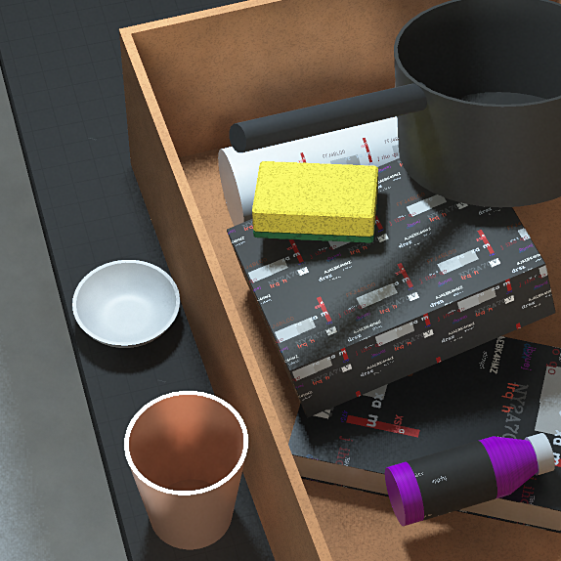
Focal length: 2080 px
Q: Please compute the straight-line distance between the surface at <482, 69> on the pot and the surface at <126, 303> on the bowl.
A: 0.36 m
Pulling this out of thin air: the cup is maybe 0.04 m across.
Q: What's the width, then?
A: 0.09 m
